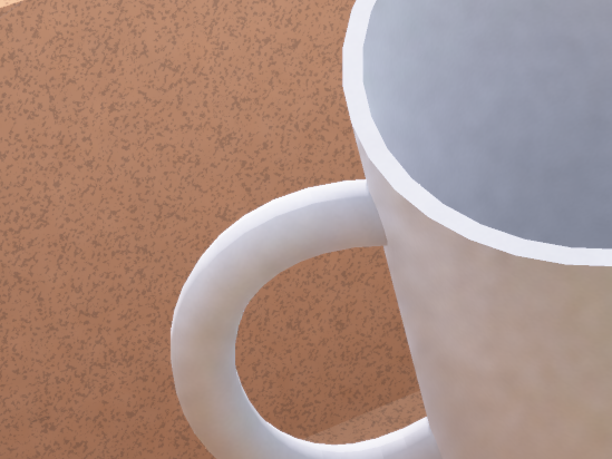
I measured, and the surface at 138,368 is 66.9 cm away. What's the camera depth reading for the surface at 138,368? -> The camera is 66.9 cm from the surface at 138,368.
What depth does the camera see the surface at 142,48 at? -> The depth is 63.6 cm.
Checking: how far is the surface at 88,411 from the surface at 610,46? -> It comes to 14.9 cm.
